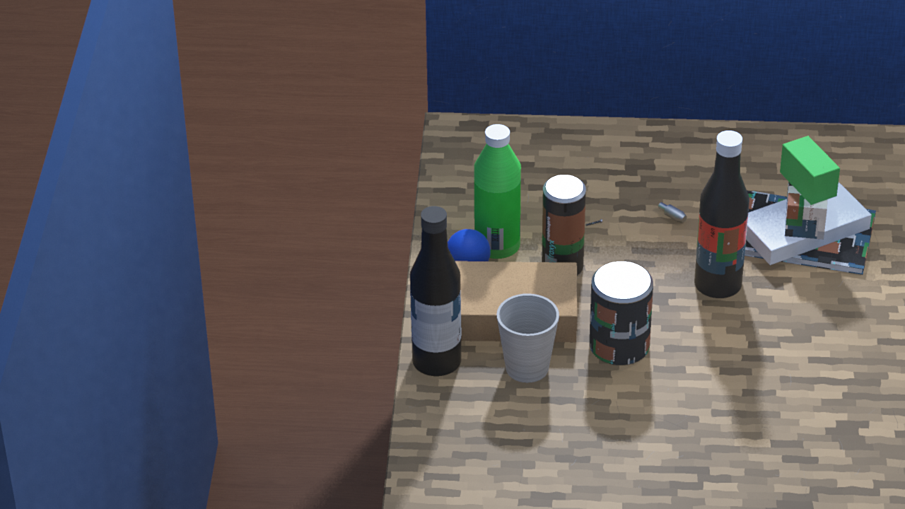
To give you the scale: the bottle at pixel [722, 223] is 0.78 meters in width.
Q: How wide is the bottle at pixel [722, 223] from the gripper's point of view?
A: About 0.06 meters, going by the photo. Is 0.78 meters a typo?
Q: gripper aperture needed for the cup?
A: 0.06 meters
